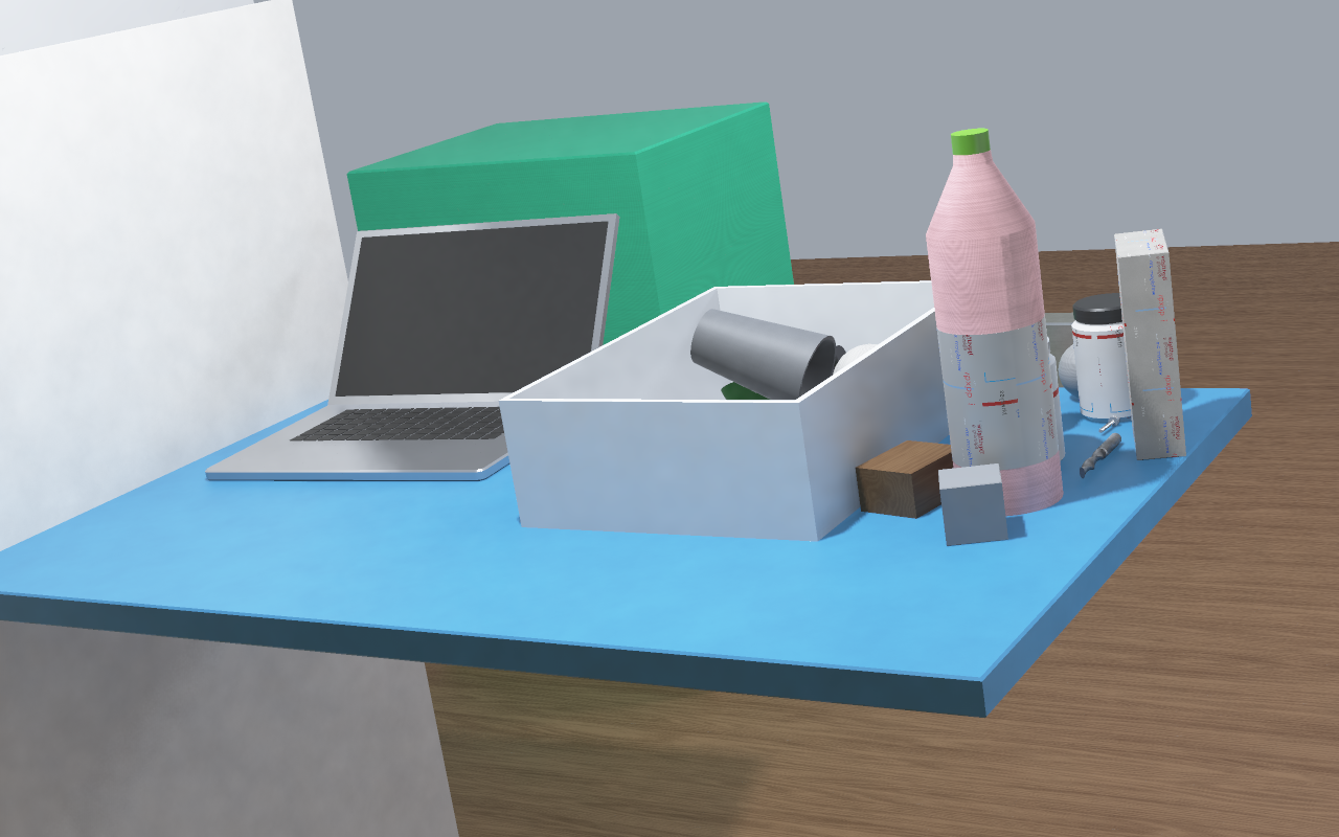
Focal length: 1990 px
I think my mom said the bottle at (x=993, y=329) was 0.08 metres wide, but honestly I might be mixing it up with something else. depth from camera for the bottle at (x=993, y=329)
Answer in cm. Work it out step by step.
Physical size ≈ 8.7 cm
Edge pixels: (936, 328), (1044, 316)
Size in pixels = √((1044 − 936)² + (328 − 316)²) = 109 px
Depth = focal length × physical size / size in pixels = 1990 × 8.7 / 109 = 158.8 cm
